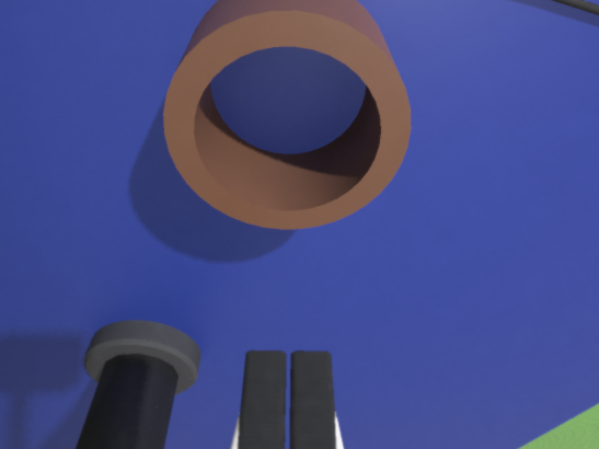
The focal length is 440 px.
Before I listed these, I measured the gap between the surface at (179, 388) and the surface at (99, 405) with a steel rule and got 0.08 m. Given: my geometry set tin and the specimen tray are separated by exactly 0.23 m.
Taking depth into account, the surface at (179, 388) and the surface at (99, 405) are 0.08 m apart.
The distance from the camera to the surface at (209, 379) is 0.43 m.
